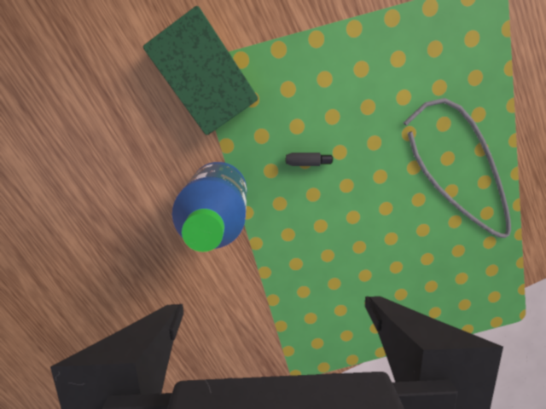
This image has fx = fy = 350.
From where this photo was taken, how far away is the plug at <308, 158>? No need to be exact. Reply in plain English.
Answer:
Depth: 37 cm.
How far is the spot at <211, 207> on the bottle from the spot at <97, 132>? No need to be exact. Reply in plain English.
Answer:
It's about 18 cm.
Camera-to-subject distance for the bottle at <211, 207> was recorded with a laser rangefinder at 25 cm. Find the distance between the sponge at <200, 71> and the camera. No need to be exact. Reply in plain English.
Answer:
It's 31 cm away.
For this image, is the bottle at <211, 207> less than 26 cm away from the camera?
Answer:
yes
